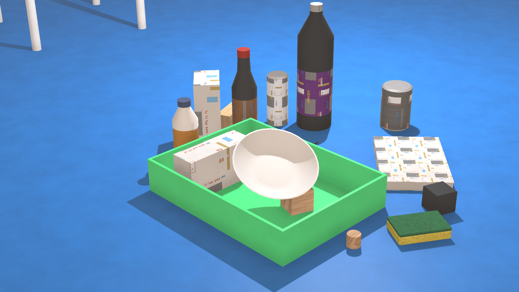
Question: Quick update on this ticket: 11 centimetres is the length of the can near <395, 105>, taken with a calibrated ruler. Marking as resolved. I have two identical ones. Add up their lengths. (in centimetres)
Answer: 22 centimetres

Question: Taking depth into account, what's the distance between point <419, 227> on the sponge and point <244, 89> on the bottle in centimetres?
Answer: 48 centimetres

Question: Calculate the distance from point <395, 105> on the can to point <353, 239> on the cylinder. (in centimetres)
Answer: 47 centimetres

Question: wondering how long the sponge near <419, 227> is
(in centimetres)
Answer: 10 centimetres

